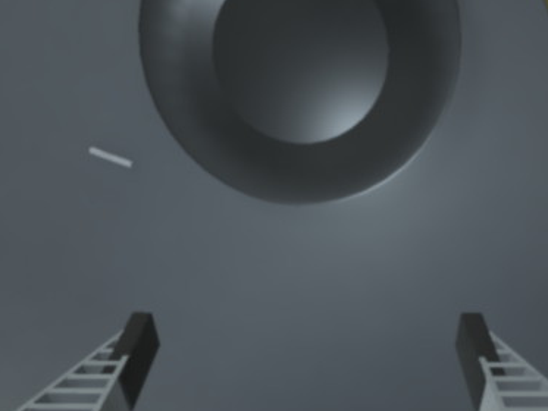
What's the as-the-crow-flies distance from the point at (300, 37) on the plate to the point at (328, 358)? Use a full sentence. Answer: As the crow flies, the point at (300, 37) on the plate to the point at (328, 358) is 343 millimetres.
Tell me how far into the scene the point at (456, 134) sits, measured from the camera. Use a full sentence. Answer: In camera coordinates, the point at (456, 134) has a depth of 400 millimetres.
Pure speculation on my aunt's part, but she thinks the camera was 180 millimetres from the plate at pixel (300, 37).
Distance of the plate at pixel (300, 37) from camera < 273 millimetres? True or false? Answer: False.
